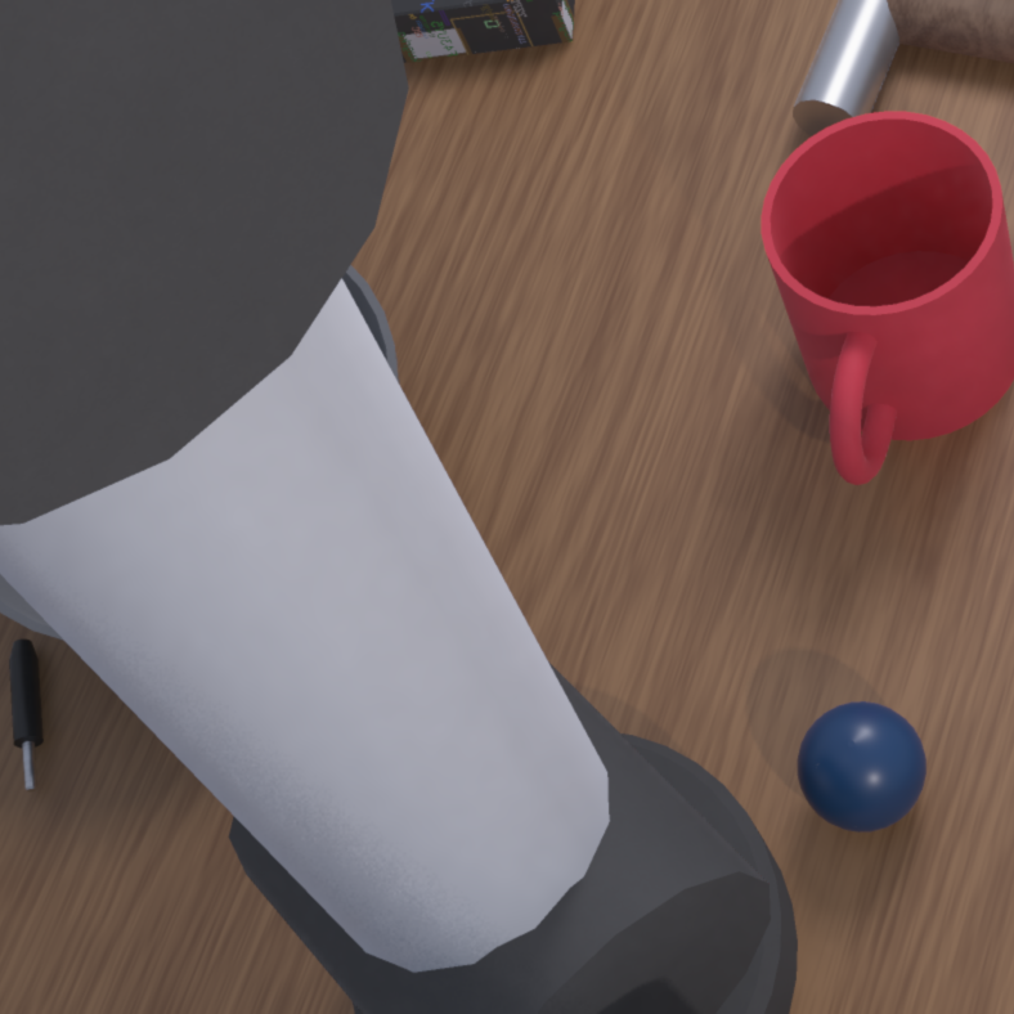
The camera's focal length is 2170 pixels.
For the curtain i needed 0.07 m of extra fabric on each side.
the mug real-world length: 0.11 m
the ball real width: 0.04 m
